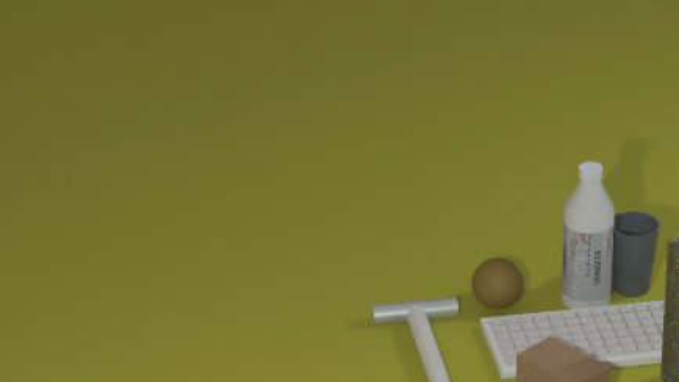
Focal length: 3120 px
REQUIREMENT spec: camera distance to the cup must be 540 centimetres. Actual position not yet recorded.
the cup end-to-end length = 11 centimetres
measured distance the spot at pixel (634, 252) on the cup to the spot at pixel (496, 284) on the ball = 18 centimetres
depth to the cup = 403 centimetres
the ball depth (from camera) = 400 centimetres
